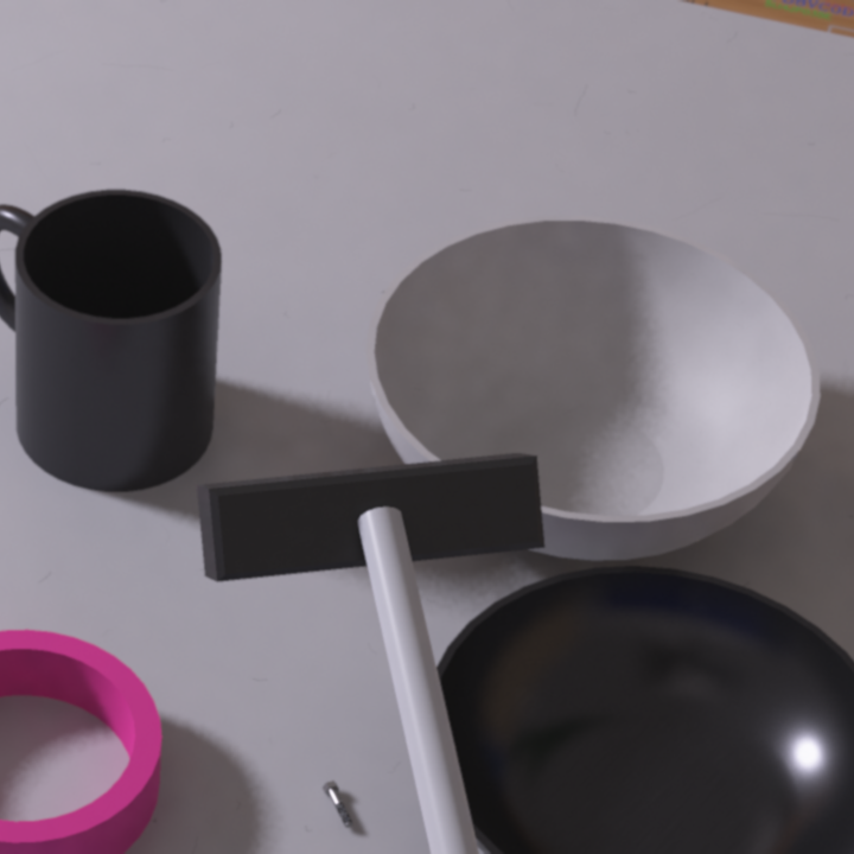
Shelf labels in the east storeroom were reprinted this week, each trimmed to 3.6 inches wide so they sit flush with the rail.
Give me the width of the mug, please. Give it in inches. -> roughly 2.9 inches
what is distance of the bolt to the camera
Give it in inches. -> roughly 43.9 inches
